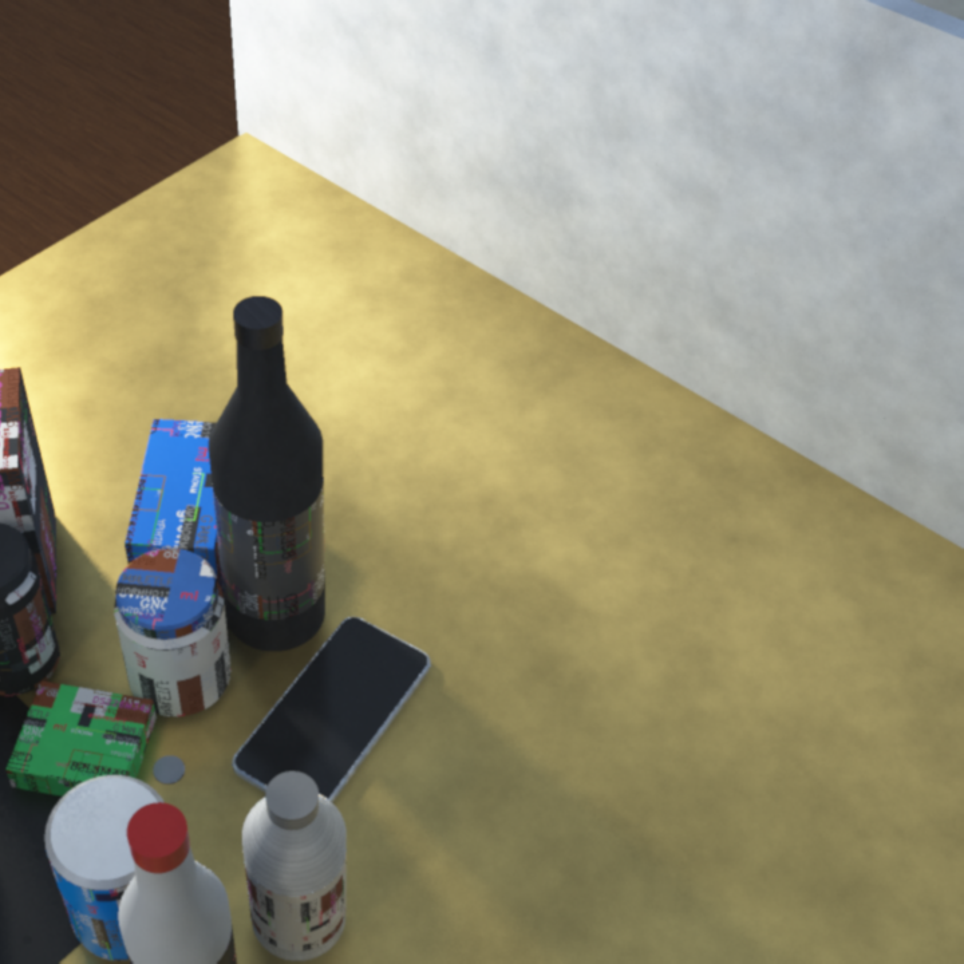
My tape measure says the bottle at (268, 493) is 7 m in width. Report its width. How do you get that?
7 m can't be right, so I'll go by the picture.
Distance ≈ 91.3 cm
Edges: (212, 476), (323, 471)
Apparent span = √((323 − 212)² + (476 − 471)²) = 111 px
Focal length ≈ 1400 px
Actual span = distance × apparent span / focal length = 91.3 × 111 / 1400 = 7.2 cm
